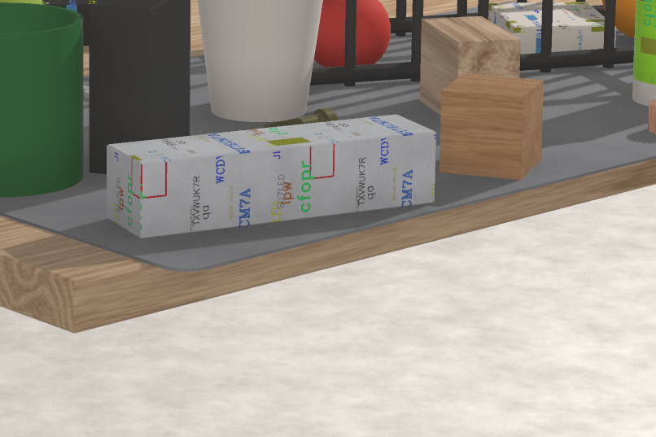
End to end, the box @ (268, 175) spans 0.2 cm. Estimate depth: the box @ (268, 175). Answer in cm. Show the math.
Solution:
0.2 cm can't be right, so I'll go by the picture.
Actual size: about 18.6 cm
Opposite edges: (107, 193), (434, 159)
Apparent size = sqrt((434 - 107)^2 + (193 - 159)^2) = 329 px
Focal length: about 2850 px
Depth = focal length * actual size / apparent size = 2850 * 18.6 / 329 = 161.1 cm
